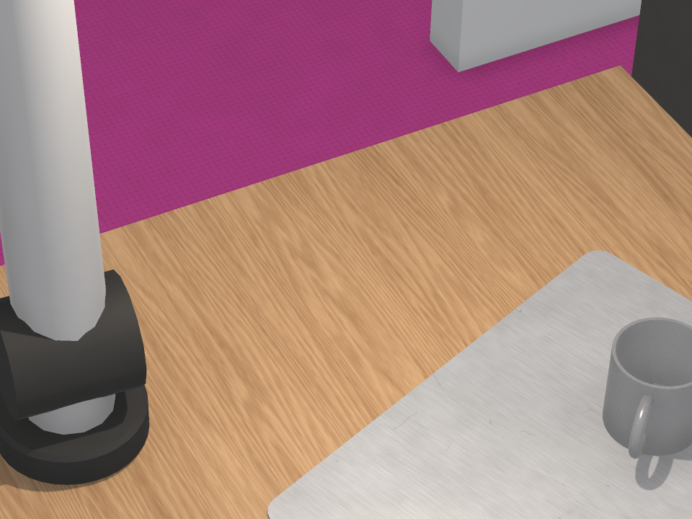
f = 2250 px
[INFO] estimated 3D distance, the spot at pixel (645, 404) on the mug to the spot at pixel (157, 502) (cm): 40
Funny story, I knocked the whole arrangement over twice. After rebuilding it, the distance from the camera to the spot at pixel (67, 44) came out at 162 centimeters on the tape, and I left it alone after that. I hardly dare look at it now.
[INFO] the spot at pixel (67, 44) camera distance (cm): 162
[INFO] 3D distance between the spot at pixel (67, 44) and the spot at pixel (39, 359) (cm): 27
